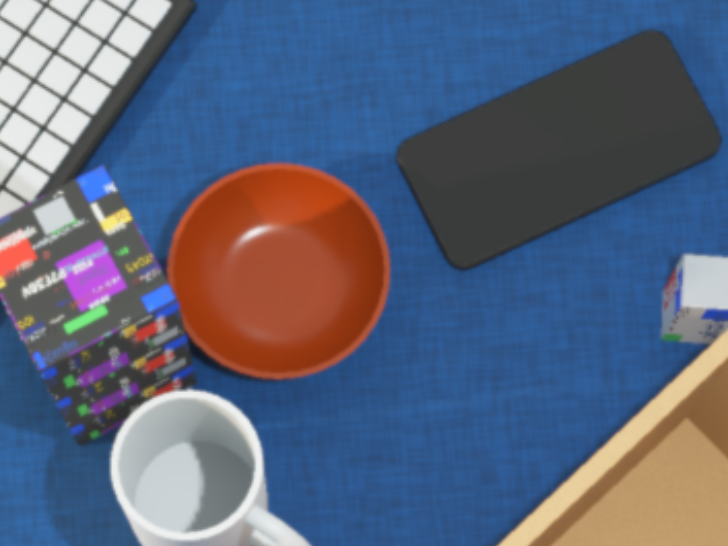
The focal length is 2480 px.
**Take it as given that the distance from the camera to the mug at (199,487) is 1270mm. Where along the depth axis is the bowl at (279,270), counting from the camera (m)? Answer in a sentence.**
Seen from the camera, the bowl at (279,270) lies at a depth of 1.3 metres.

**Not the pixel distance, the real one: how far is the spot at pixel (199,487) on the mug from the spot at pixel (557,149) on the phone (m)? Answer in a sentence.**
The distance from the spot at pixel (199,487) on the mug to the spot at pixel (557,149) on the phone is 0.26 metres.

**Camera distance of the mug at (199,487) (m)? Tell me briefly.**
The camera depth at the mug at (199,487) is 1.27 metres.

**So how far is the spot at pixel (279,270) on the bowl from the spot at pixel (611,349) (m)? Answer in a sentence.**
As the crow flies, the spot at pixel (279,270) on the bowl to the spot at pixel (611,349) is 0.178 metres.

